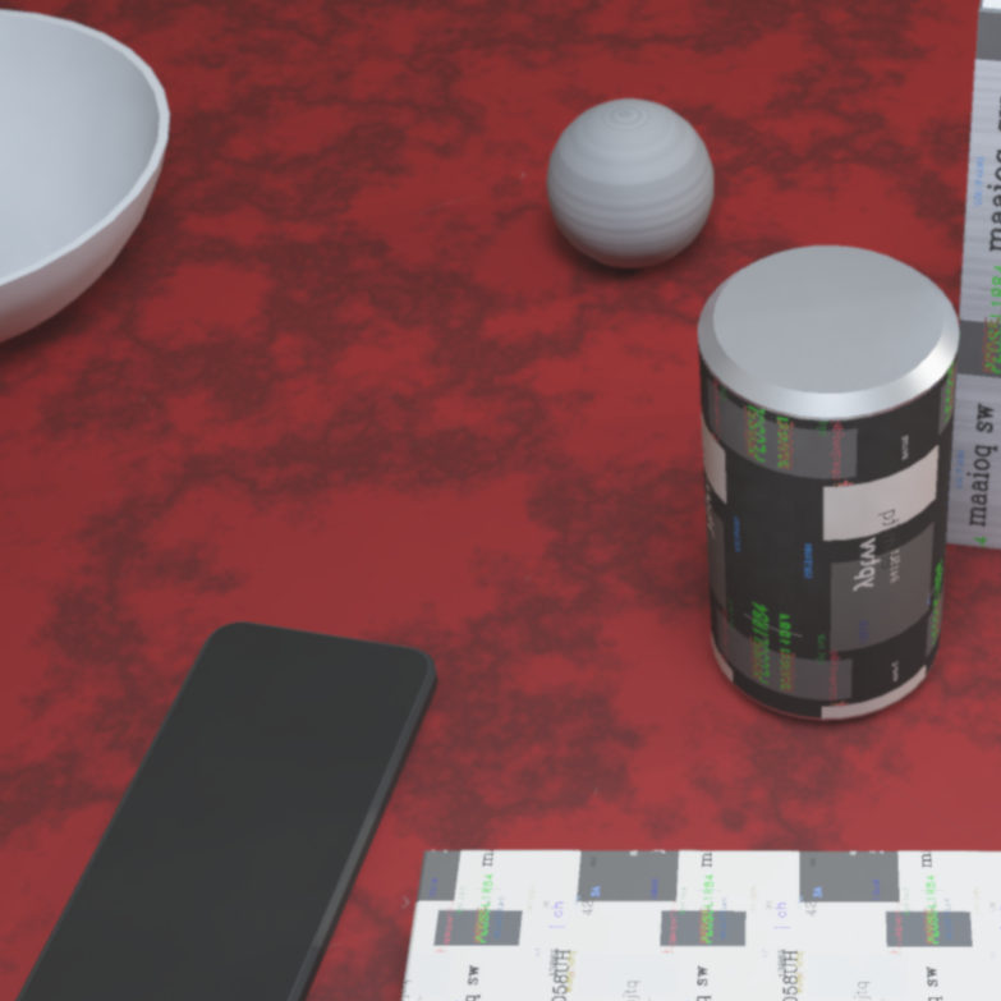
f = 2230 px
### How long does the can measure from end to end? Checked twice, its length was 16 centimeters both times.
You said it's 16 centimeters.

